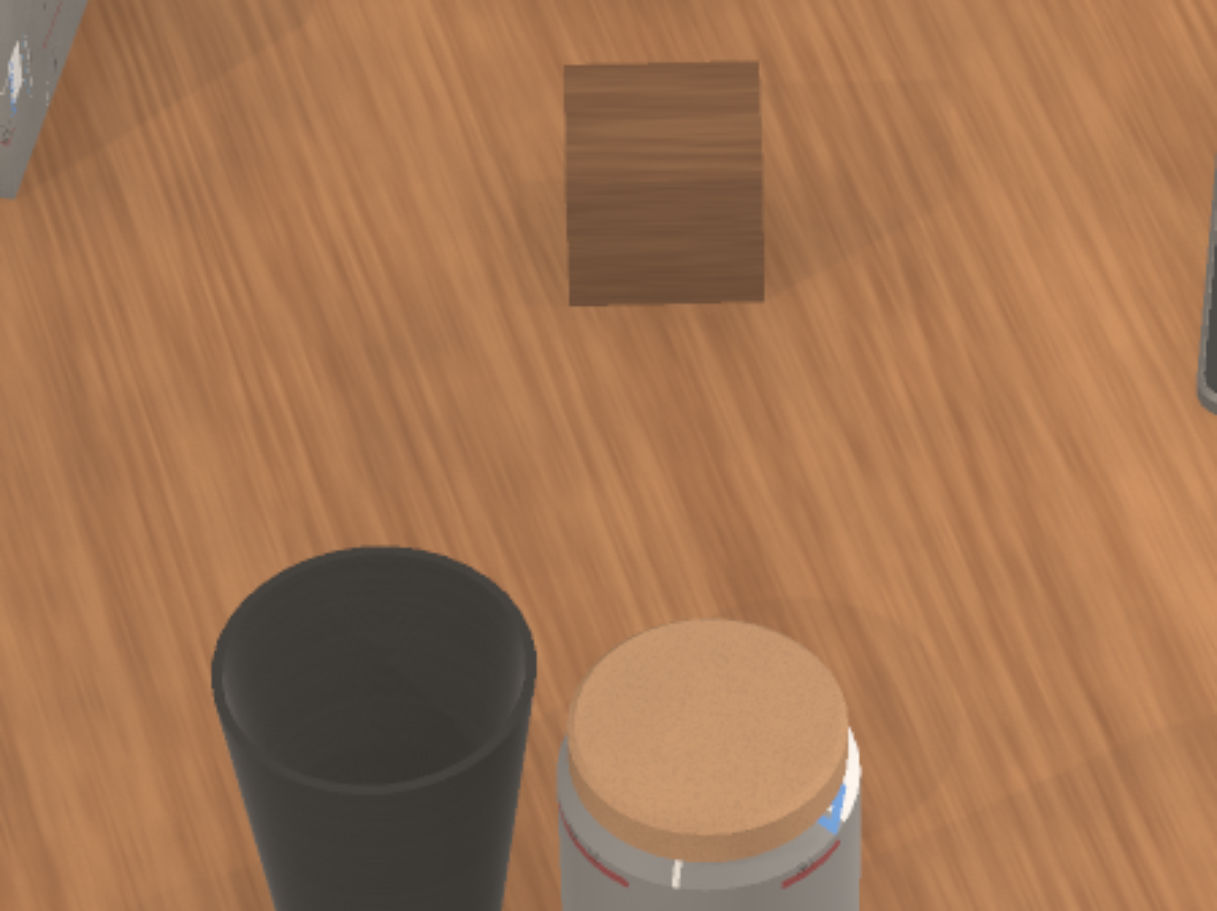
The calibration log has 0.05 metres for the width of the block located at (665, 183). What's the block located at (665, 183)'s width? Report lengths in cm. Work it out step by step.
Real span = 5.0 cm (your figure)
No estimate is needed, so the answer is 5.0 cm.
